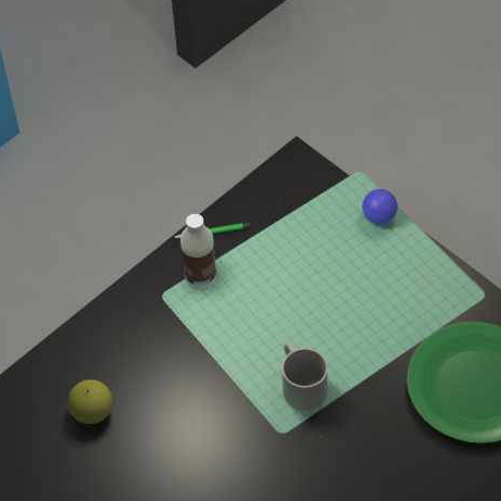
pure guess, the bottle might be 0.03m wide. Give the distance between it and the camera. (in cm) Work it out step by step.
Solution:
Real size ≈ 5.6 cm
Edge pixels: (181, 253), (213, 250)
Size in the image = sqrt((213 - 181)^2 + (253 - 250)^2) = 32 px
Focal length ≈ 1650 px
Distance from the camera = focal length * real size / size in the image = 1650 * 5.6 / 32 = 288.8 cm
